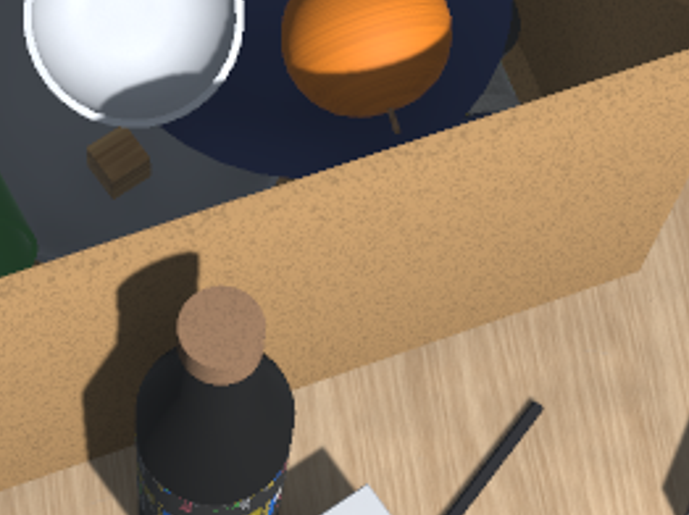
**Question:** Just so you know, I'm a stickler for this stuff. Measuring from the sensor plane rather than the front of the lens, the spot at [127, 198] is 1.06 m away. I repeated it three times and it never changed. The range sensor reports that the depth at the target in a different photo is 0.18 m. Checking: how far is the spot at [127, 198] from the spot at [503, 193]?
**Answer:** roughly 0.22 m

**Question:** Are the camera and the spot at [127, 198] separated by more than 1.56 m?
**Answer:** no

